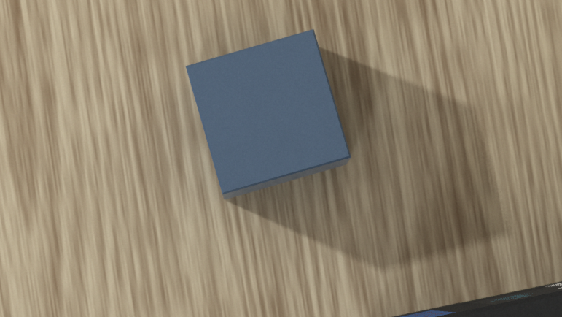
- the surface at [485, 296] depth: 47.3 cm
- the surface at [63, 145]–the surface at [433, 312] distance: 8.9 cm
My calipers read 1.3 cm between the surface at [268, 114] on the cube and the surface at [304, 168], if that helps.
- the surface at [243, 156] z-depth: 45.8 cm
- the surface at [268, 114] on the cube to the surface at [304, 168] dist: 1.3 cm
